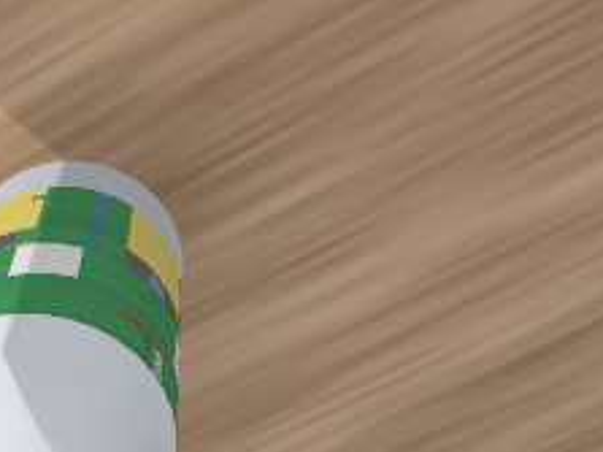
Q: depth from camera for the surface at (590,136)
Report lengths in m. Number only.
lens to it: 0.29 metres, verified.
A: 0.29
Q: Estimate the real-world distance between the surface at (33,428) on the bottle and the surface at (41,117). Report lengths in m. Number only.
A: 0.106
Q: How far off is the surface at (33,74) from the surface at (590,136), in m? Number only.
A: 0.136
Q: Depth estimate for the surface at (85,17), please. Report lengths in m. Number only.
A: 0.267
